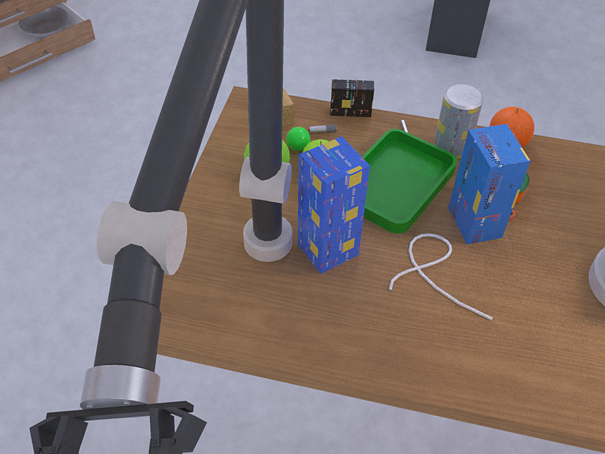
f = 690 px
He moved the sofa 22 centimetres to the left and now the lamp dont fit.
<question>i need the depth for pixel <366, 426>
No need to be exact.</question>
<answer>169 centimetres</answer>
